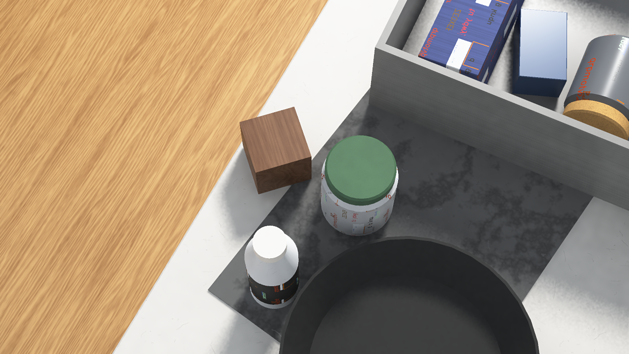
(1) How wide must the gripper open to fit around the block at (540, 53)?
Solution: approx. 2.1 inches
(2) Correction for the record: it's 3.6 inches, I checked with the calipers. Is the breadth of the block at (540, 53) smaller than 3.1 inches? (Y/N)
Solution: N
